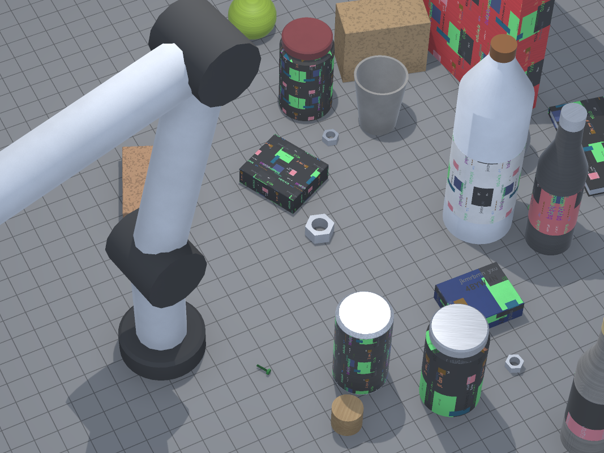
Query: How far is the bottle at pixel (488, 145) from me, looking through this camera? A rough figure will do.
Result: About 7 feet.
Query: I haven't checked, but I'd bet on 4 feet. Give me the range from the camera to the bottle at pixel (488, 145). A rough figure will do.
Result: Close to 7 feet.
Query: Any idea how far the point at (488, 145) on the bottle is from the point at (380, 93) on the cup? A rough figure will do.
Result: Straight line: 1 foot.
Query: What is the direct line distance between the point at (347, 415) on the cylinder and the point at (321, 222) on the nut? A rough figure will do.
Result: 1 foot
